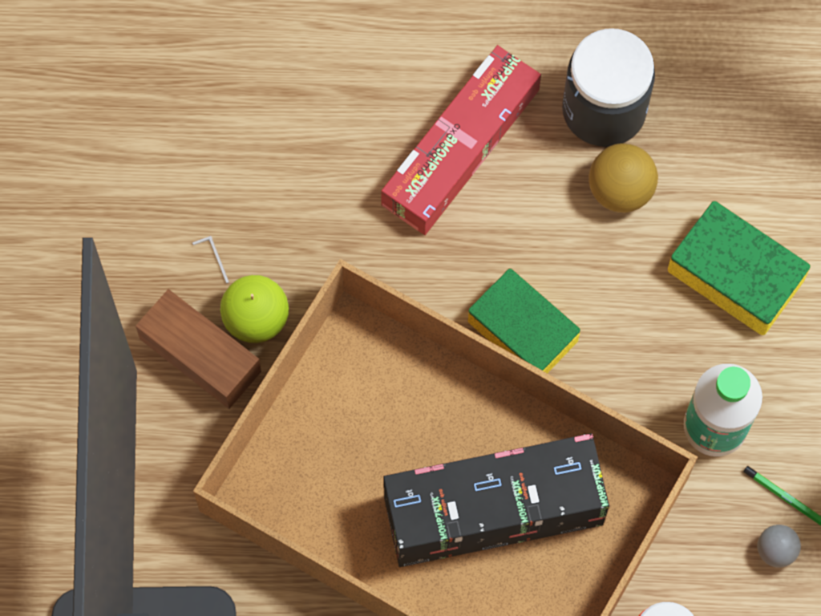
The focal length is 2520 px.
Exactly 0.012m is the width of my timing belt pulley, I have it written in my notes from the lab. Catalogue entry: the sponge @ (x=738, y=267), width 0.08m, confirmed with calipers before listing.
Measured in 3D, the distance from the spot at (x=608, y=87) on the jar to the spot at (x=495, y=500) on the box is 0.41m.
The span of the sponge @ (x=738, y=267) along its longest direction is 0.11m.
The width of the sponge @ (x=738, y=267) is 0.08m.
